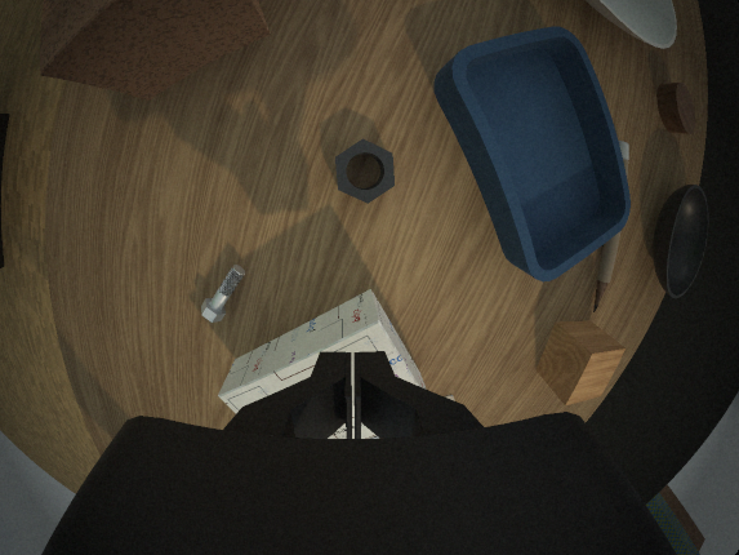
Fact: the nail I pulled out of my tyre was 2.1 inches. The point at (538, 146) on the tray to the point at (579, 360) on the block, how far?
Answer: about 5.3 inches
